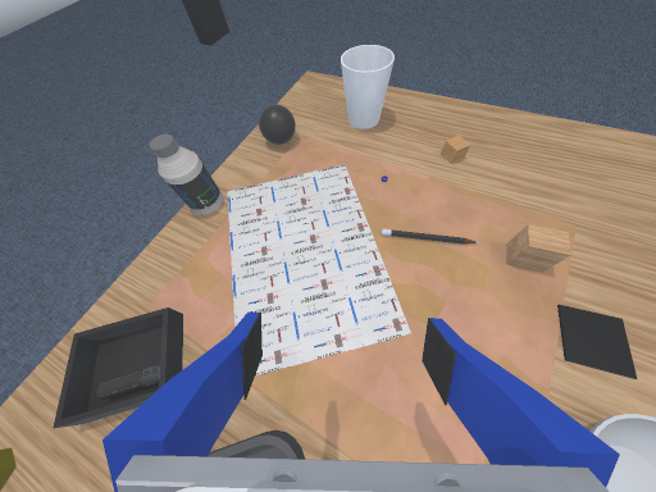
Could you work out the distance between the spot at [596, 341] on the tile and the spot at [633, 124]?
approximately 76.3 inches

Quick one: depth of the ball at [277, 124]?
approximately 17 inches

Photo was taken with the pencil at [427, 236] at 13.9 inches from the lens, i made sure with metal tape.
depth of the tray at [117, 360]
approximately 12.1 inches

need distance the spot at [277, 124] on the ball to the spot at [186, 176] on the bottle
approximately 7 inches

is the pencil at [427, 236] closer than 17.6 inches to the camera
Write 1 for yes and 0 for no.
1

